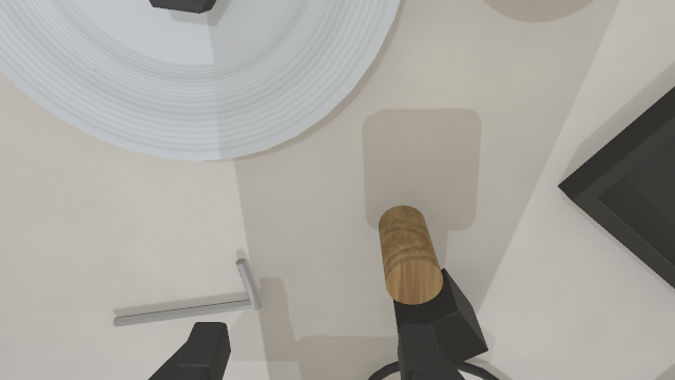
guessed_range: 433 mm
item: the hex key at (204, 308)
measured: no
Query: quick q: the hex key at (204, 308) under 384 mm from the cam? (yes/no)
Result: yes
